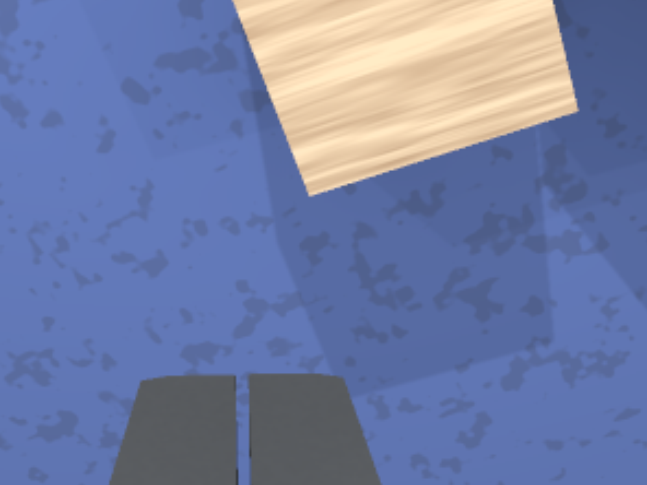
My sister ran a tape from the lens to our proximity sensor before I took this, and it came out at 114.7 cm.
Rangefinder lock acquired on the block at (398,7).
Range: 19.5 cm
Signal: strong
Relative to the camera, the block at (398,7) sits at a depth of 19.5 cm.
